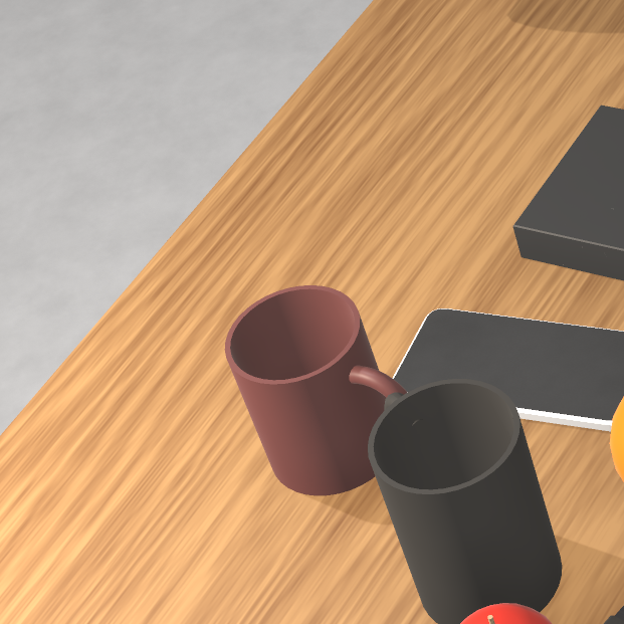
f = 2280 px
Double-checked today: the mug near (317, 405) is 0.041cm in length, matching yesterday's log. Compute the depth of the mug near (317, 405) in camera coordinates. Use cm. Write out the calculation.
0.041cm can't be right, so I'll go by the picture.
Actual size ~ 11.5 cm
Edges: (281, 289), (362, 484)
Apparent size = sqrt((362 - 281)**2 + (484 - 289)**2) = 211 px
Distance from the camera = focal length * actual size / apparent size = 2280 * 11.5 / 211 = 124.3 cm
